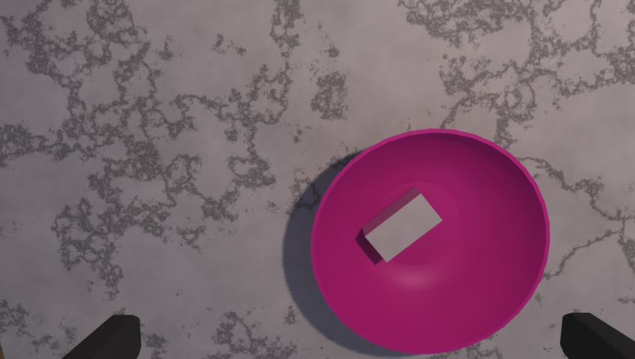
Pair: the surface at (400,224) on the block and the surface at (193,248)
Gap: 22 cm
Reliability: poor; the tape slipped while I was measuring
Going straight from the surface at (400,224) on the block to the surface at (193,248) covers 18 cm.
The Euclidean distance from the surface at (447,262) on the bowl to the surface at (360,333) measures 10 cm.
